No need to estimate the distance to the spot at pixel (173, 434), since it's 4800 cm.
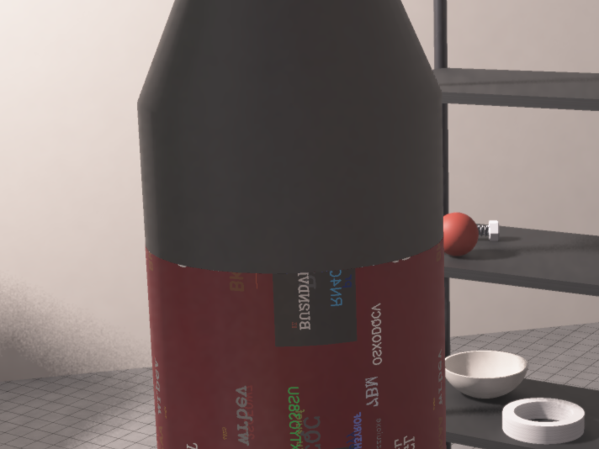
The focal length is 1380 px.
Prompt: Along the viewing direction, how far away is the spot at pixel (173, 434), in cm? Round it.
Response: About 34 cm, going by the photo. Is 4800 cm a typo?

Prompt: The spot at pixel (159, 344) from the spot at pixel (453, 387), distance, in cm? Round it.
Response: I'd say 165 cm.

